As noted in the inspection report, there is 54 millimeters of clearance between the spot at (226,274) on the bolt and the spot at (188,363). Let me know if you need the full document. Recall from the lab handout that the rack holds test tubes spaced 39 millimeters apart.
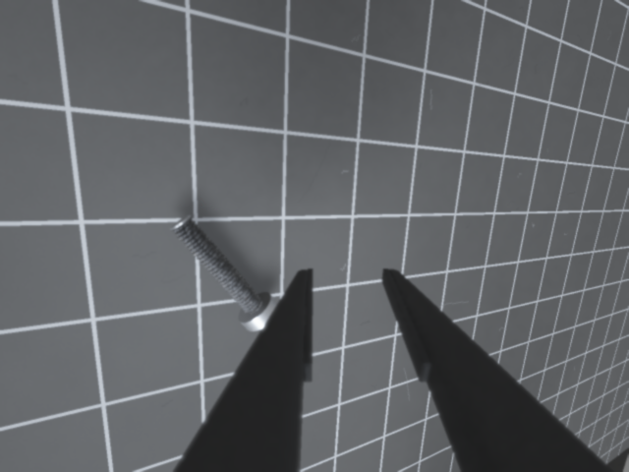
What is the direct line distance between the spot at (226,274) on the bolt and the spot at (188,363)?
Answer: 54 millimeters
